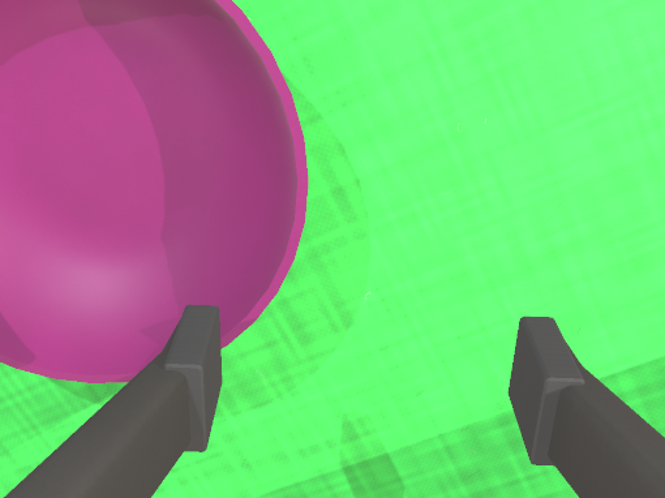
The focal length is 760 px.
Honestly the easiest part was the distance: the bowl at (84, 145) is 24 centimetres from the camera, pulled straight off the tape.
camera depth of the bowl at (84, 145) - 24 centimetres.
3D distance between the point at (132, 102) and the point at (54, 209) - 4.8 centimetres.
